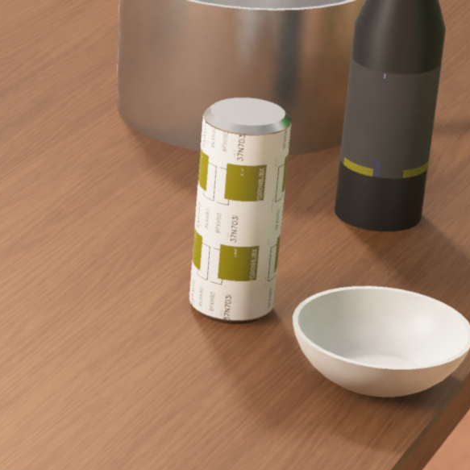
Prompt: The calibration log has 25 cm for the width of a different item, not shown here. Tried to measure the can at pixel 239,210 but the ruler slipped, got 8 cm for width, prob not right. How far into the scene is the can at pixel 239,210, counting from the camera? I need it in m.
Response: Maybe 1.29 meters.

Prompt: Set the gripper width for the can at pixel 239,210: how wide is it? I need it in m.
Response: Maybe 0.05 meters.

